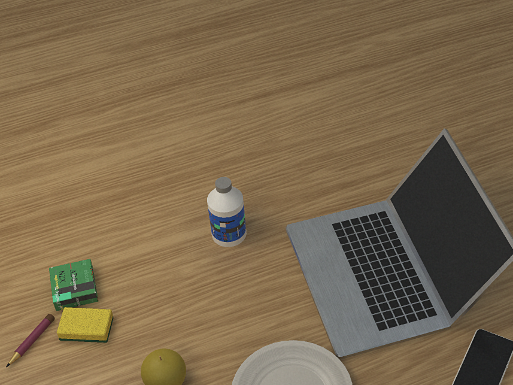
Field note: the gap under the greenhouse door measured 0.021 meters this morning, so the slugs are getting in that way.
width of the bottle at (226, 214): 0.06 meters
